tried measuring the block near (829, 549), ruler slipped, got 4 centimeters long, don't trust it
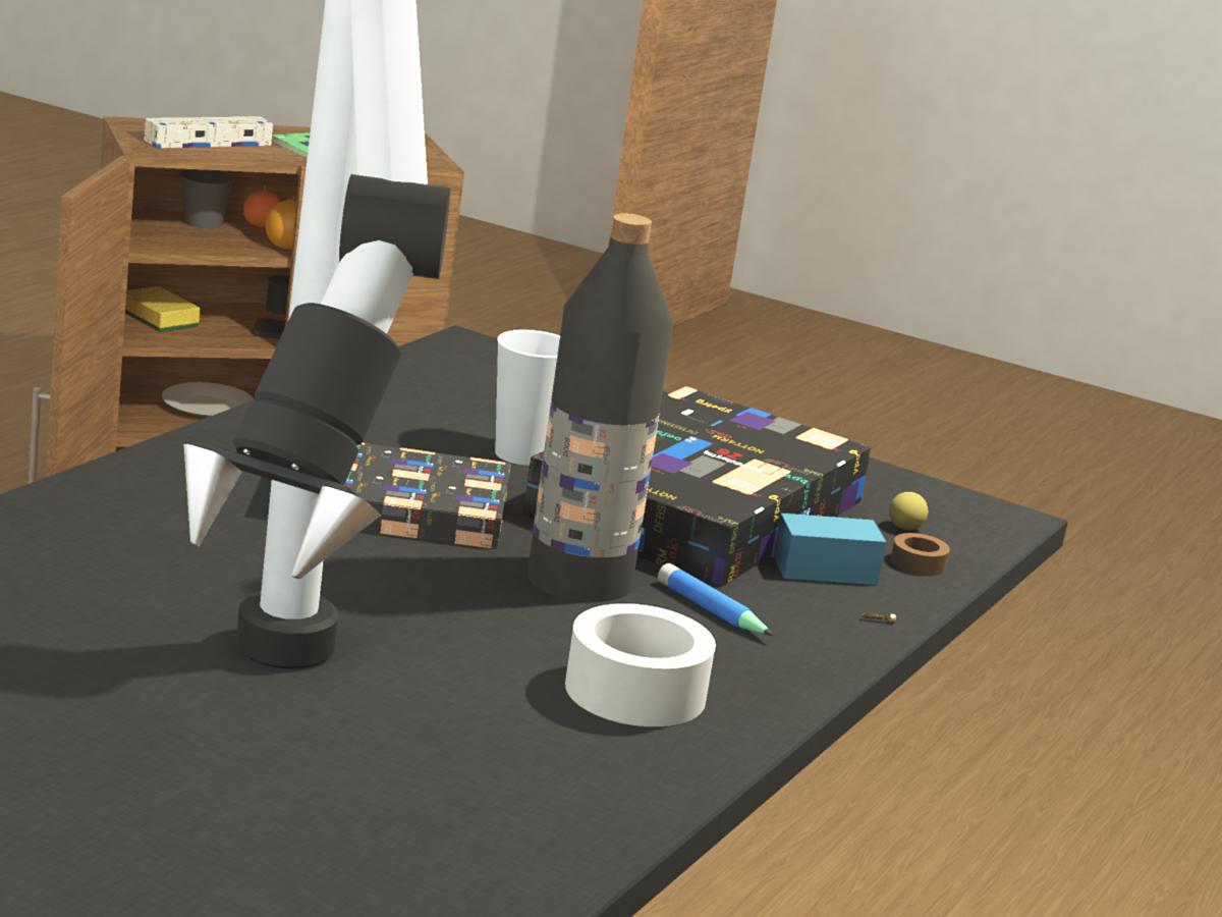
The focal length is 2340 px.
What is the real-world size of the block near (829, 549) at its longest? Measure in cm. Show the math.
Depth ≈ 200.9 cm
Edge pixels: (775, 545), (883, 553)
Apparent size = √((883 - 775)² + (553 - 545)²) = 108 px
Real size = depth · apparent size / focal length = 200.9 · 108 / 2340 = 9.3 cm
